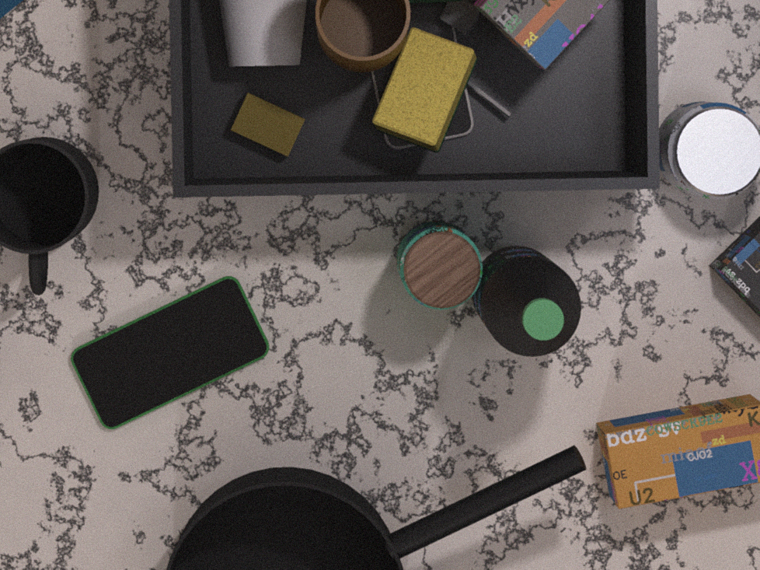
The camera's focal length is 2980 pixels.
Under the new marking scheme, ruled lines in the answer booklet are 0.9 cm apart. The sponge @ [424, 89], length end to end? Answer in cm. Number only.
9
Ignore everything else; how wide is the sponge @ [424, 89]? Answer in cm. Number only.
6
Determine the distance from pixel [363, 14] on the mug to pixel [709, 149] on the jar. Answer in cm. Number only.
30
